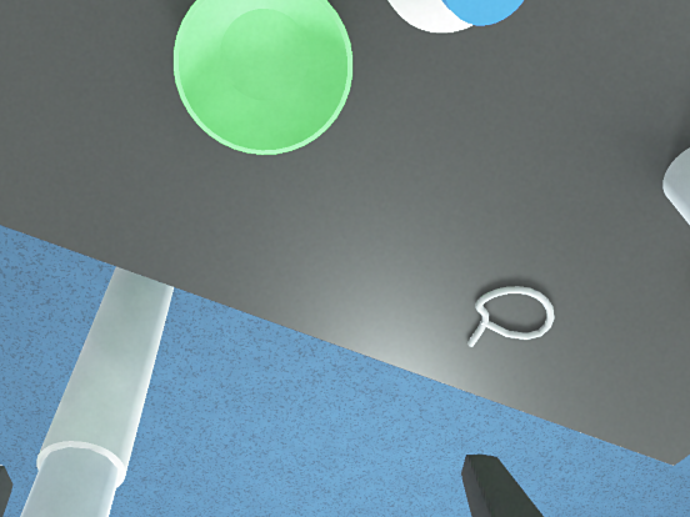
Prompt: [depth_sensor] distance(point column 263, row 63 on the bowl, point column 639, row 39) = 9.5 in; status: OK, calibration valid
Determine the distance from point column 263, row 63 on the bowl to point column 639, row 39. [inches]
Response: 9.5 in

